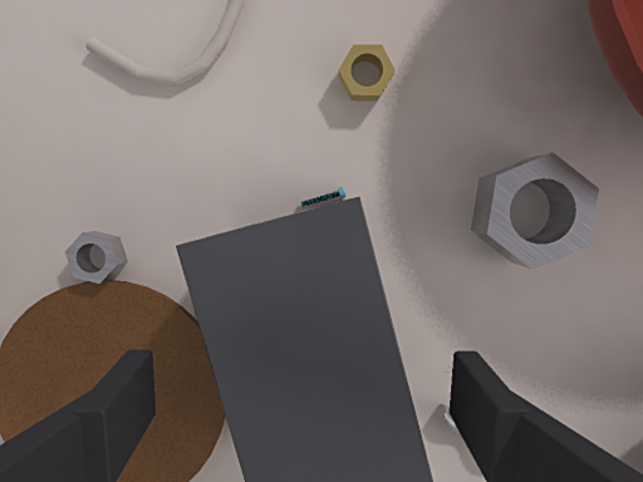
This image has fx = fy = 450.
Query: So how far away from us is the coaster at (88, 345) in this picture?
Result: ~193 mm
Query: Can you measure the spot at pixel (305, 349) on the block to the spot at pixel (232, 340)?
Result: ~20 mm
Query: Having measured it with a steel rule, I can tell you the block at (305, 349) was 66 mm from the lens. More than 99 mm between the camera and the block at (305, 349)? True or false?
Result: false
